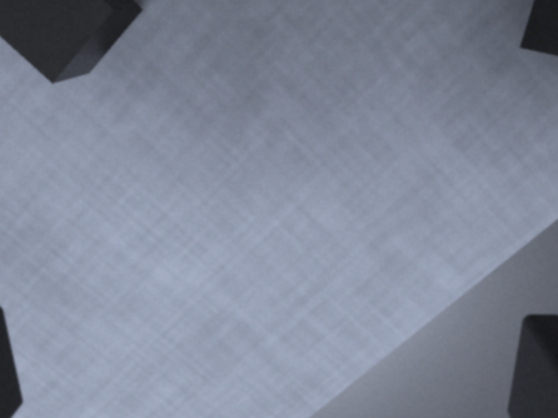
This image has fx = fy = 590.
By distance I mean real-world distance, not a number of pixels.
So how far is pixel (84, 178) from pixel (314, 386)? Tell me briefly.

About 4.3 inches apart.

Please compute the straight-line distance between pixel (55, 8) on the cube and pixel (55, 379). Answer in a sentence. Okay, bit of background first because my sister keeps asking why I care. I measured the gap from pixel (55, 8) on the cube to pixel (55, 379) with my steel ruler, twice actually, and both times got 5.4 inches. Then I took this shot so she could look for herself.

The stated value is 5.4 inches.

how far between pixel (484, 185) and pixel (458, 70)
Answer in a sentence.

I get 1.5 inches.

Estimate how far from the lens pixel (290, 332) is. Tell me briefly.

Depth: 8.3 inches.

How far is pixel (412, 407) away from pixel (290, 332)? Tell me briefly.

2.3 inches

